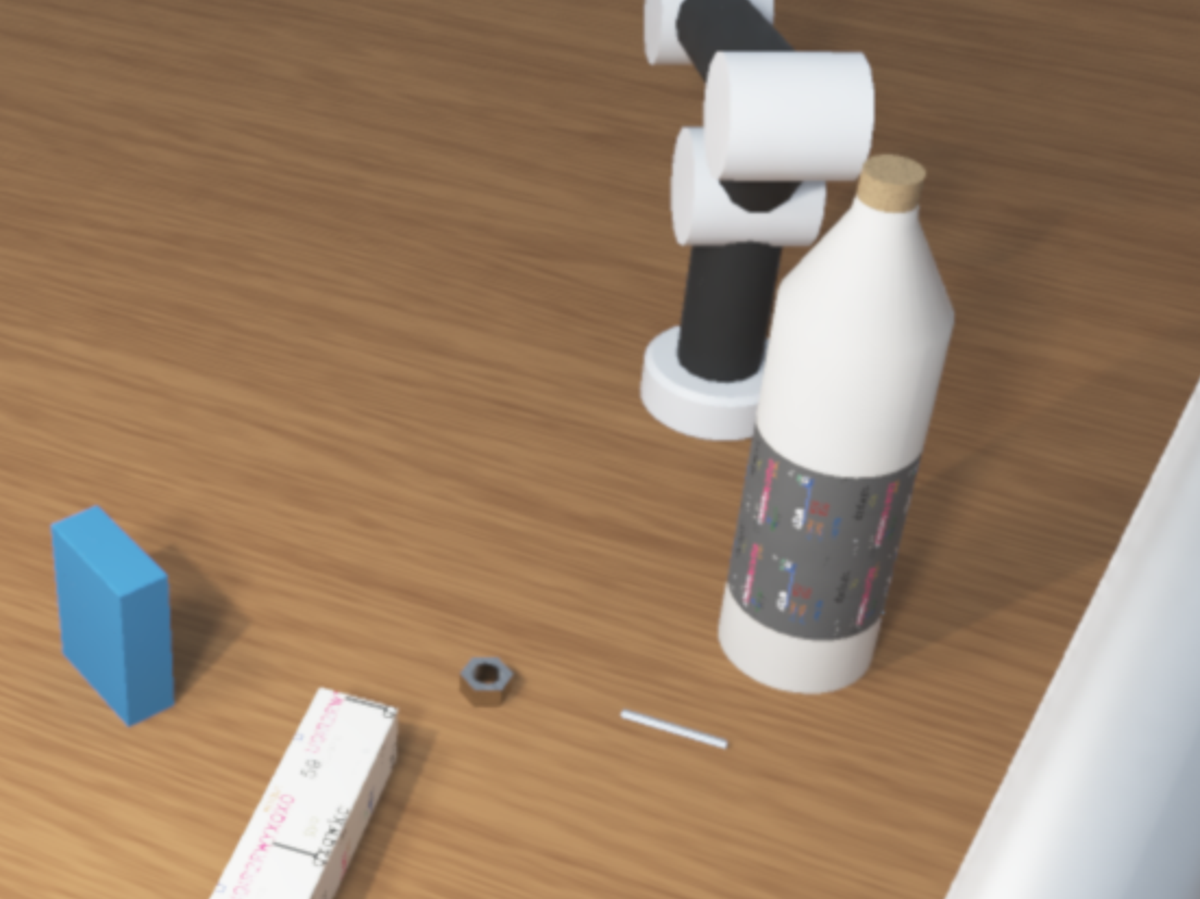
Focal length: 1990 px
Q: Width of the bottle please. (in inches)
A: 3.3 inches
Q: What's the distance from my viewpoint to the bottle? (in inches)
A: 39.9 inches
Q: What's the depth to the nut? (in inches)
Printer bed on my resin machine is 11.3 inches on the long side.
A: 44.1 inches
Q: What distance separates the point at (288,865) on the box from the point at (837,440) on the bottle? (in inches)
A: 13.8 inches
